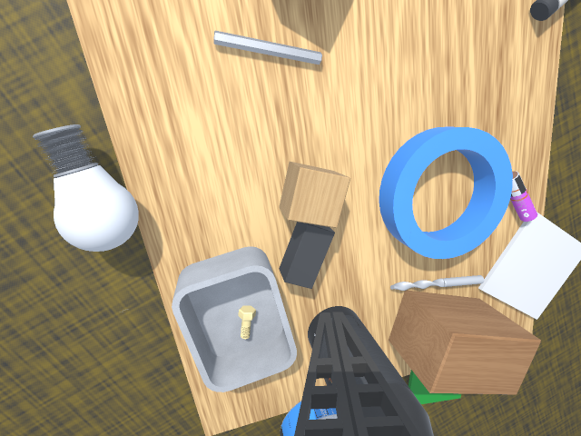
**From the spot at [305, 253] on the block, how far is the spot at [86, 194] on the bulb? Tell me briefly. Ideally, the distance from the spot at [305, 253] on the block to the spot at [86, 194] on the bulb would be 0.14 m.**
Around 0.149 m, point to point.

